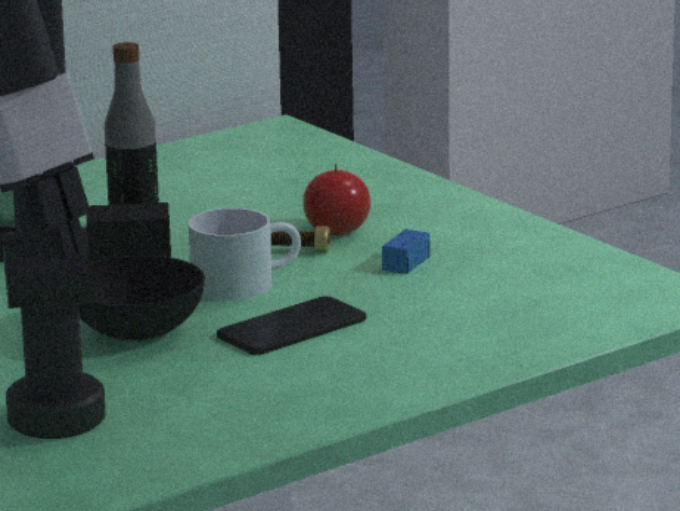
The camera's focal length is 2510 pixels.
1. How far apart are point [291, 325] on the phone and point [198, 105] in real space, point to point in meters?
About 0.74 m.
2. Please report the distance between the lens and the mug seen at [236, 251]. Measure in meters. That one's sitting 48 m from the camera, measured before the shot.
Roughly 2.76 m. The 48 m figure must have the wrong number or unit.
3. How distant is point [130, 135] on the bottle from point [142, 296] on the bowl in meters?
I'd say 0.25 m.
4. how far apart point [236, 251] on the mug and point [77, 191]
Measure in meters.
0.83 m or so.
